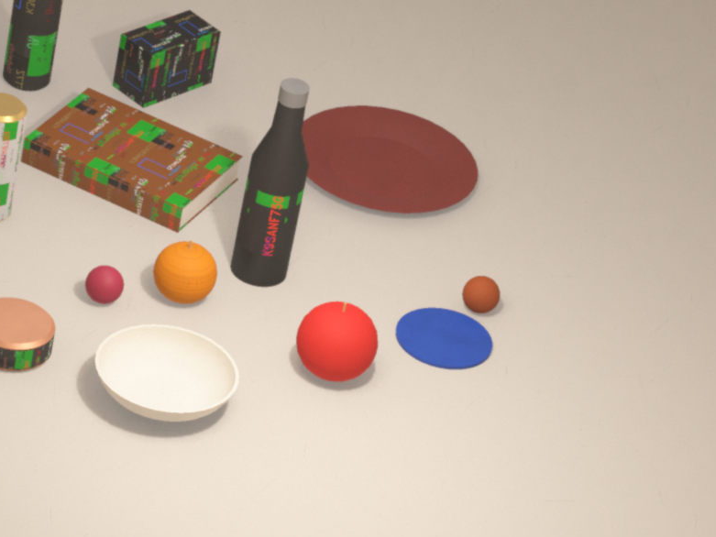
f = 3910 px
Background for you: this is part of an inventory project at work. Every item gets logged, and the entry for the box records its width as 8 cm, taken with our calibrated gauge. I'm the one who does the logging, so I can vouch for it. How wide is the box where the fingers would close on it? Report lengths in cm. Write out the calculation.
Actual size = 8.0 cm (from the question)
So the width is 8.0 cm.
